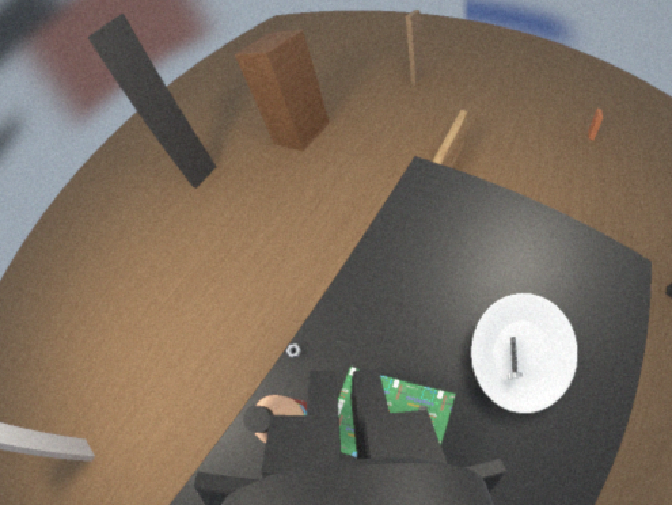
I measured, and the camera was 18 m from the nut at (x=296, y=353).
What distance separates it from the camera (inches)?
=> It looks closer to 18.1 inches, so I'd double-check that 18 m.
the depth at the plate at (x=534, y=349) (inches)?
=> The camera is 15.5 inches from the plate at (x=534, y=349).
